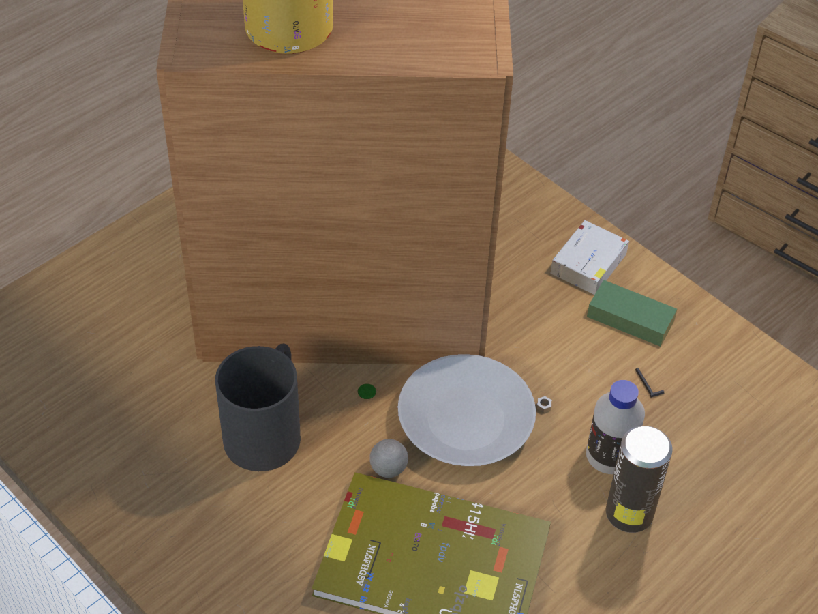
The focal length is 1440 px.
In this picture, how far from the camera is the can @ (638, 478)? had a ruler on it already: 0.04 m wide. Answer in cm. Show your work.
True size = 4.0 cm (your figure)
Endpoints: (614, 473), (663, 485)
Apparent size = √((663 − 614)² + (485 − 473)²) = 50 px
Depth = focal length × true size ÷ apparent size = 1440 × 4.0 ÷ 50 = 115.2 cm
